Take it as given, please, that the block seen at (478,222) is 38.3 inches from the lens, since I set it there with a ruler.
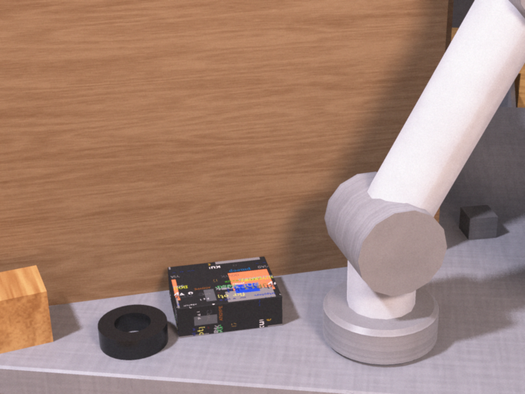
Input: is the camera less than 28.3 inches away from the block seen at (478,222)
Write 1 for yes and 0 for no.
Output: 0
